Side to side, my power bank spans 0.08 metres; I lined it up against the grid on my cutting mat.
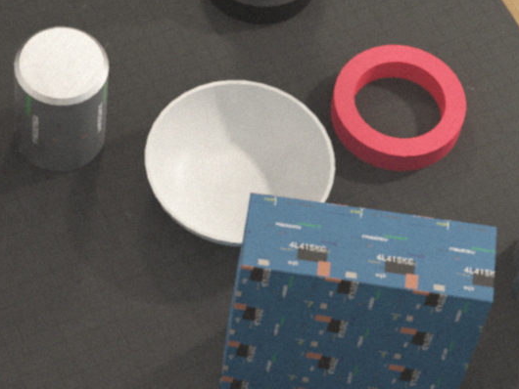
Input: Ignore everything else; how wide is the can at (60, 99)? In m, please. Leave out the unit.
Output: 0.07
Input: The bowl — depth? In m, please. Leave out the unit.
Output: 1.77
